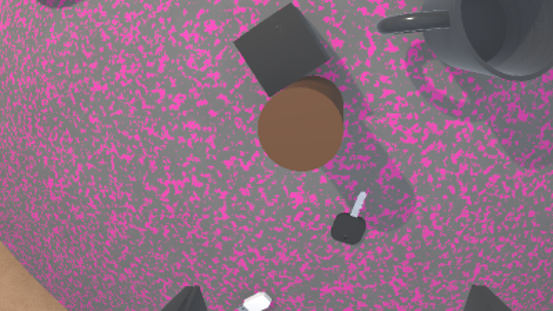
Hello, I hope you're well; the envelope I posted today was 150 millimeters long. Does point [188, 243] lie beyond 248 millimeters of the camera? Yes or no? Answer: yes
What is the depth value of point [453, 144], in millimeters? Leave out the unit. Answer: 221
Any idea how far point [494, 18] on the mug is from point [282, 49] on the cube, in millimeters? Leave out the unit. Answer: 154
